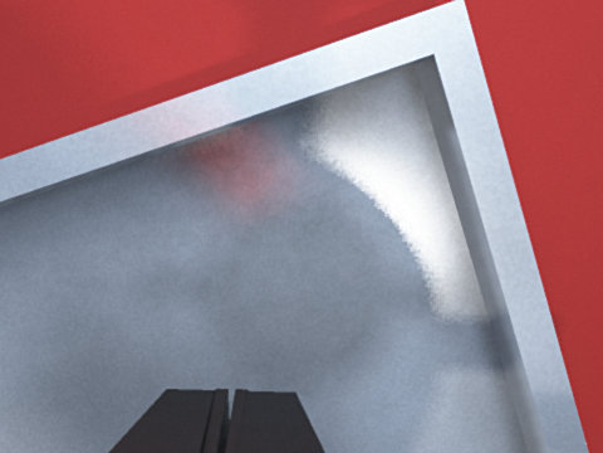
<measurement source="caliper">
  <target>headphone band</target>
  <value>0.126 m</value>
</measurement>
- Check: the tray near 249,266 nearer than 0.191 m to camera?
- Yes.
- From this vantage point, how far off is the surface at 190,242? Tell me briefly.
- 0.128 m, roughly.
